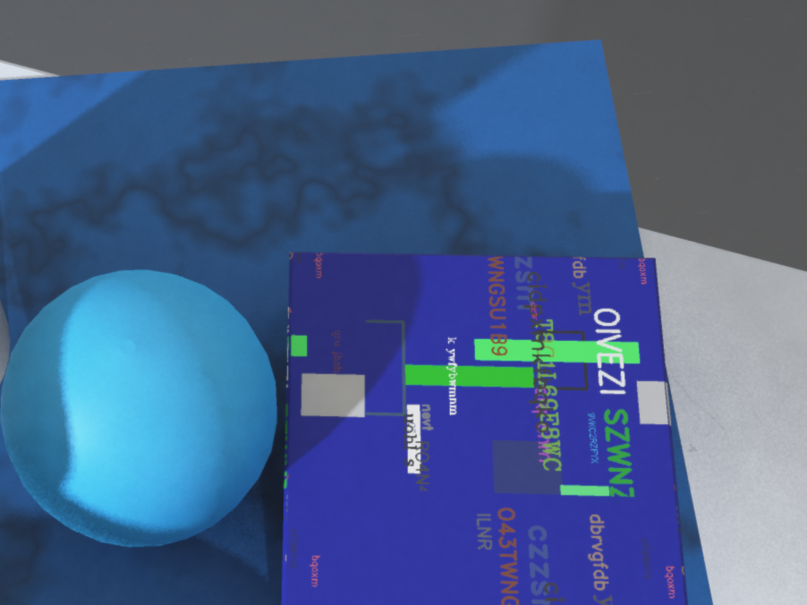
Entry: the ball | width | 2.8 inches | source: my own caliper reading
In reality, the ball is 2.8 inches wide.
